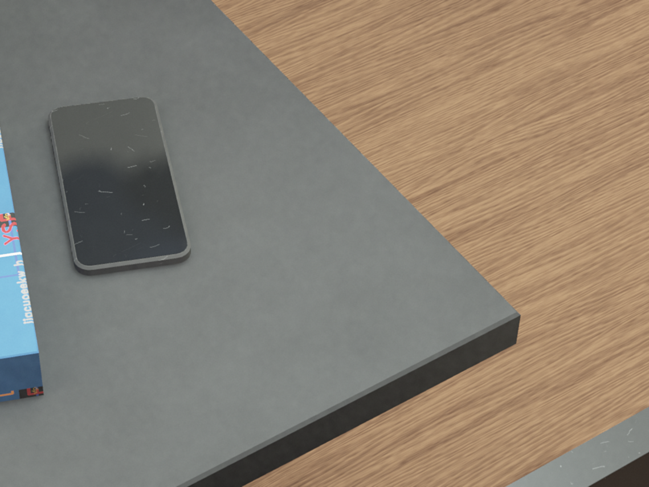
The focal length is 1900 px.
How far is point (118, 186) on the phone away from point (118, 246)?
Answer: ~0.051 m.
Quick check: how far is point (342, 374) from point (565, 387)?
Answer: ~1.031 m.
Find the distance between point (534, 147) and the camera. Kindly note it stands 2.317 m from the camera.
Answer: 2.317 m.
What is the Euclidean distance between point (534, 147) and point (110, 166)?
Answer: ~1.211 m.
